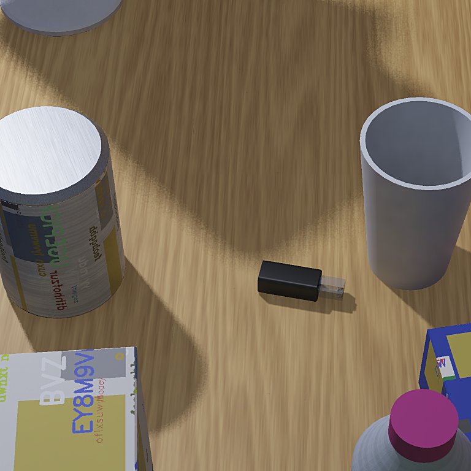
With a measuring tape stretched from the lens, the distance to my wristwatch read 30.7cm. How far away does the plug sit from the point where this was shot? Somewhere near 75.8cm.
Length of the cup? Around 11.7cm, longest side.
